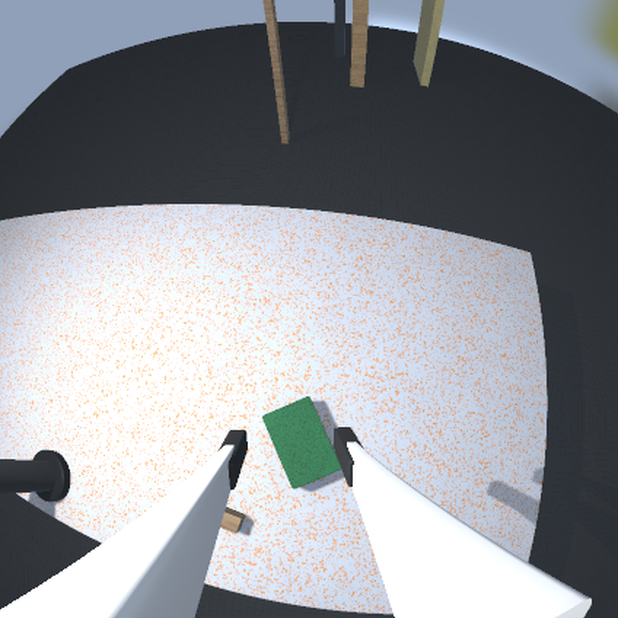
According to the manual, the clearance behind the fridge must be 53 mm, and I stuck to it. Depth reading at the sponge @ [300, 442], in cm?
37.3 cm

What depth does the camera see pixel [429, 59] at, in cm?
193.6 cm

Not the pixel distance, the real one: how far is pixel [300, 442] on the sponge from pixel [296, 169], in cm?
161 cm

